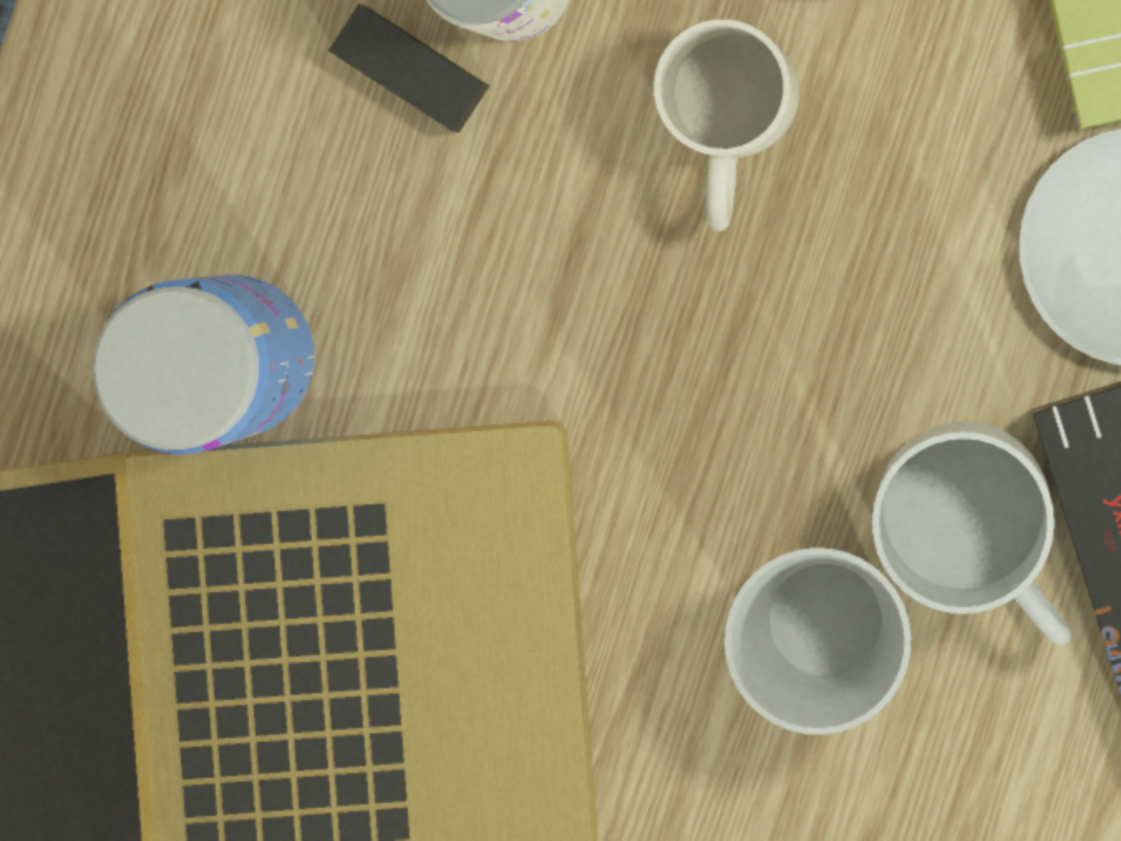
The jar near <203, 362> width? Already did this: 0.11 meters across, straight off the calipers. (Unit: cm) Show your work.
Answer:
Real size ≈ 11.0 cm, as given
There's nothing to calculate: the width is 11.0 cm.
